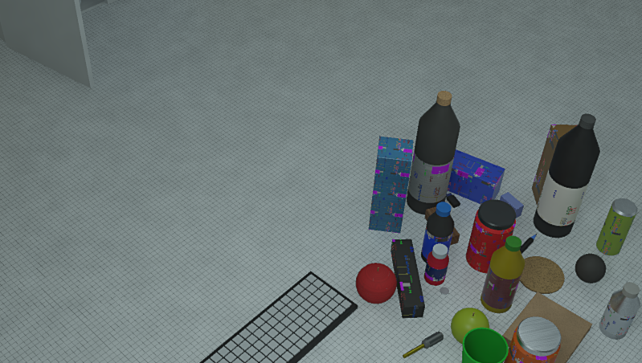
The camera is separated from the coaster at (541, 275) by 1.8 m.
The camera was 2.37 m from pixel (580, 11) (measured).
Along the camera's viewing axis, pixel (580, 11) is 2.37 m out.
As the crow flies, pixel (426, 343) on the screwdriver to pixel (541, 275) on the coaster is 0.3 m.
